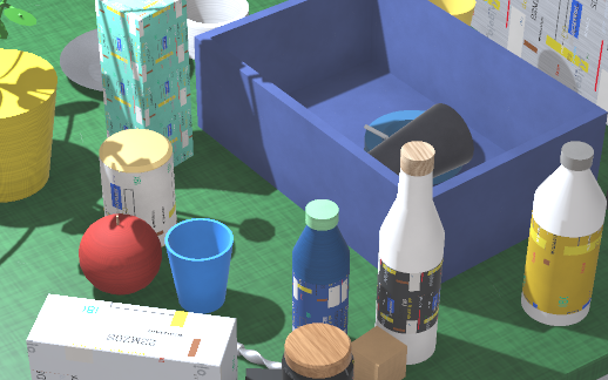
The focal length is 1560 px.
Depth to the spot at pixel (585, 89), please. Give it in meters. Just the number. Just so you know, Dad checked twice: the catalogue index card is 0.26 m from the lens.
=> 1.98
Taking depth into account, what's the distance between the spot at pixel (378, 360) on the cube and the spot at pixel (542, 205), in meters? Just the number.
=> 0.22
